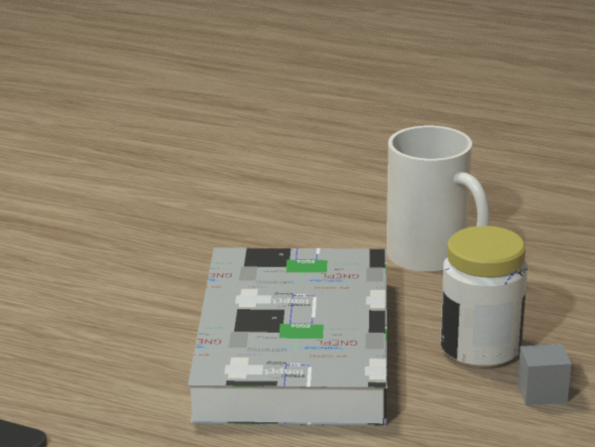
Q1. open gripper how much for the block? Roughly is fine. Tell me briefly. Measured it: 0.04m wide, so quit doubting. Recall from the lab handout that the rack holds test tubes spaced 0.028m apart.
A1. 0.04m, as you mentioned.

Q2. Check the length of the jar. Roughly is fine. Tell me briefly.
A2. It's 0.12m long.

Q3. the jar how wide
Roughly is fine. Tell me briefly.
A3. 0.07m wide.

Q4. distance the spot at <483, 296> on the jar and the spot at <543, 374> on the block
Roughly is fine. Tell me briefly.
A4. 0.08m

